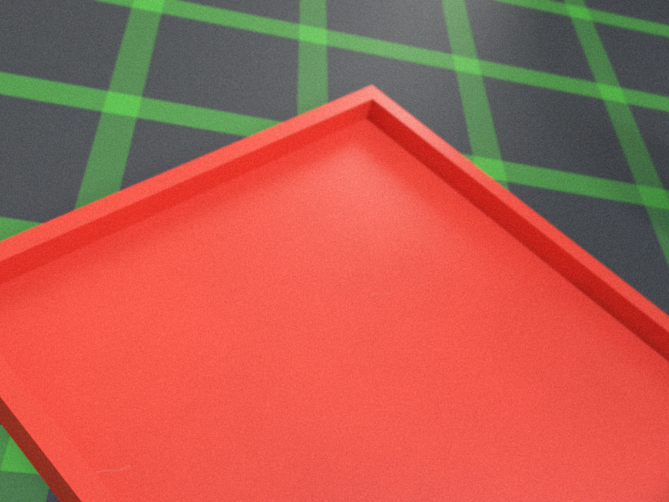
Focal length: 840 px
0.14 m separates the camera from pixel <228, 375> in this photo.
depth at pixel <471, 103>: 0.218 m.
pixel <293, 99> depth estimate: 0.201 m.
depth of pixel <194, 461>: 0.128 m.
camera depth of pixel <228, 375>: 0.14 m.
